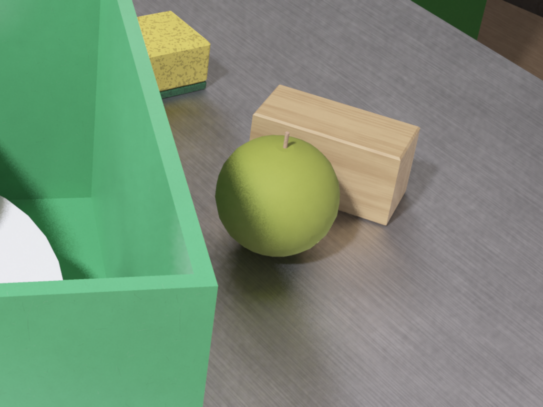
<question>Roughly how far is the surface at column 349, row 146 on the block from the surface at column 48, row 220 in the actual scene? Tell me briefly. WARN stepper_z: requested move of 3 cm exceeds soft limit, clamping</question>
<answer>Estimated: 19 cm.</answer>
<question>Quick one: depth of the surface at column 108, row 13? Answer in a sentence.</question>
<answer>I'd say 64 cm.</answer>
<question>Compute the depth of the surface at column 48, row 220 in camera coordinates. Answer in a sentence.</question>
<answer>The surface at column 48, row 220 sits about 72 cm away.</answer>
